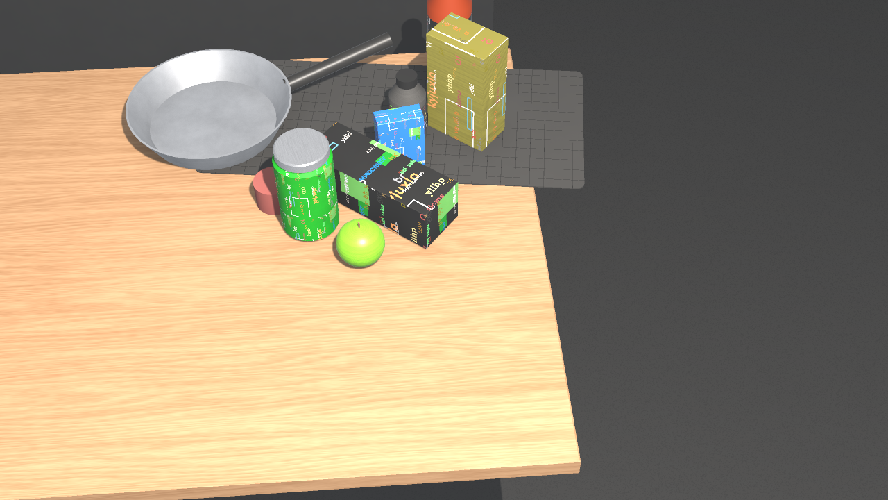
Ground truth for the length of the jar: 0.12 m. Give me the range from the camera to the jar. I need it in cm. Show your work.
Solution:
True size = 12.0 cm, as given
Edges: (297, 129), (315, 240)
Size in pixels = sqrt((315 - 297)^2 + (240 - 129)^2) = 112 px
Focal length ≈ 1180 px
Distance from the camera = focal length * true size / size in pixels = 1180 * 12.0 / 112 = 126.4 cm
